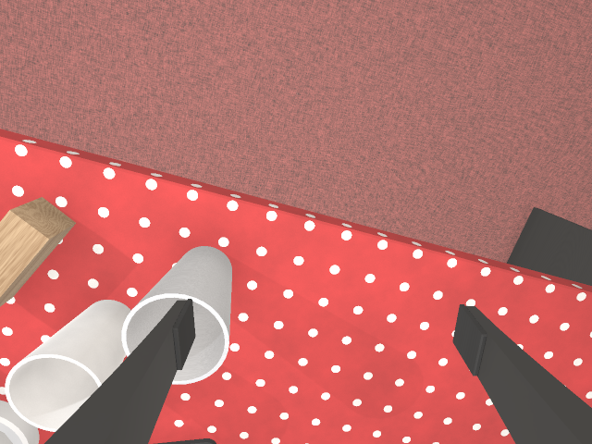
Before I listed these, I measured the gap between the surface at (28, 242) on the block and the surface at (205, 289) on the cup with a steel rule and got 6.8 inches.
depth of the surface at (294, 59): 44 inches
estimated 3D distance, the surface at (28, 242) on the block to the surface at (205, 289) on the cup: 6.8 inches
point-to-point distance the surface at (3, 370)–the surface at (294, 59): 39.4 inches
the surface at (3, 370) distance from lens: 16.7 inches
